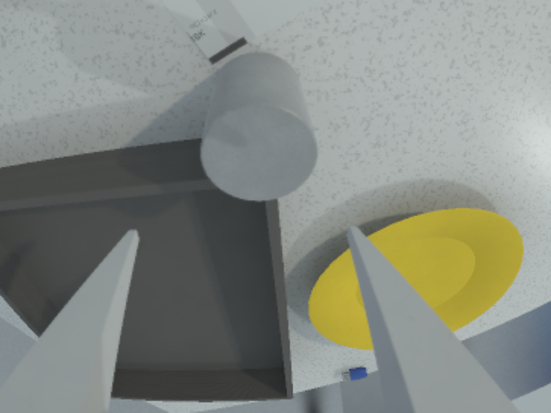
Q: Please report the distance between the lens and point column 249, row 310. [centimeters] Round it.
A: 30cm
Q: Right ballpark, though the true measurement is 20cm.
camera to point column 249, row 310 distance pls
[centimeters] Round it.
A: 20cm
